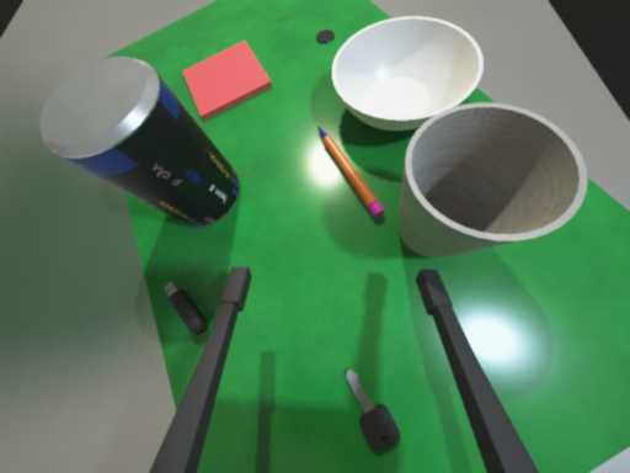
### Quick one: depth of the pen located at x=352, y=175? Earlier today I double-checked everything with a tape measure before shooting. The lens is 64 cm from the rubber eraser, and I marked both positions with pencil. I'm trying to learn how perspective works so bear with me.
20.3 cm

